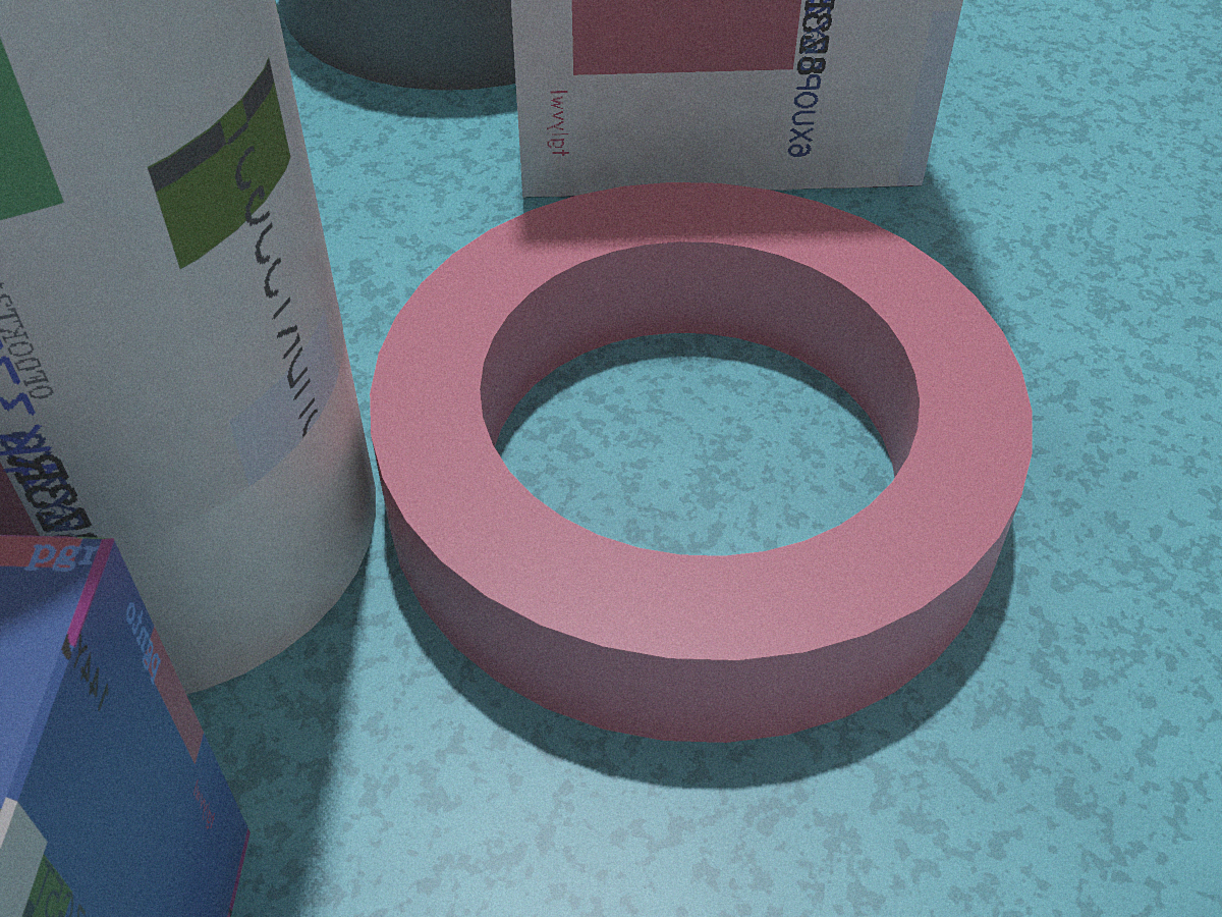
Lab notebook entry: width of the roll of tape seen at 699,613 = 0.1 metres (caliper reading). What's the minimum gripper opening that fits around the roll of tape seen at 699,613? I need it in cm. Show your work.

Actual size = 10.0 cm (given)
So the width is 10.0 cm.
